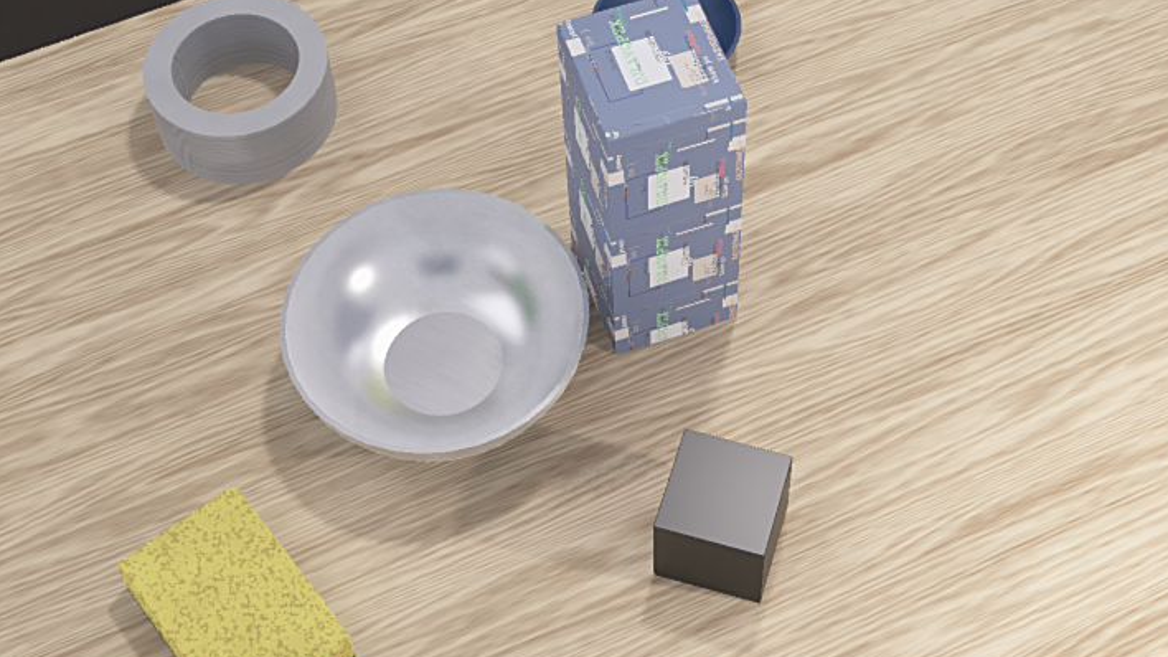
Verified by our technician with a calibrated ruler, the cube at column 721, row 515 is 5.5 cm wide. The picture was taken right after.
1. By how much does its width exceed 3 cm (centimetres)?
2.5 cm.
